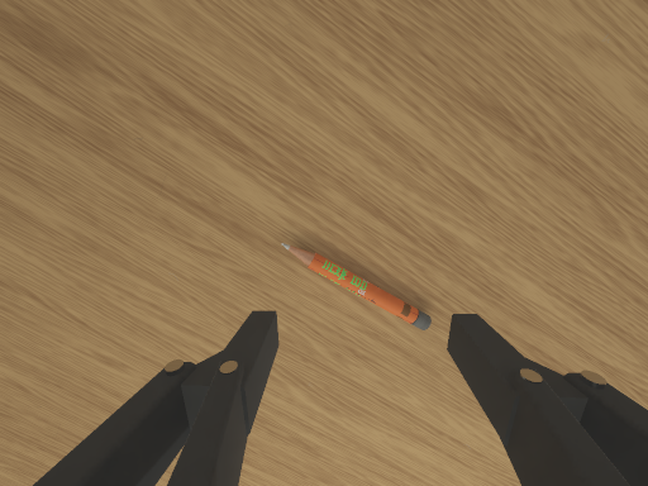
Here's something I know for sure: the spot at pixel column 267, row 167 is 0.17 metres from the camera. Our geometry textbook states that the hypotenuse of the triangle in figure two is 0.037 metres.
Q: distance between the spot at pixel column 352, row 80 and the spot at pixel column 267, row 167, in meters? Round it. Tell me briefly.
0.07 metres
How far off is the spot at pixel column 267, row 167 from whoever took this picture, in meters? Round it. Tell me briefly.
It's 0.17 metres, as stated.
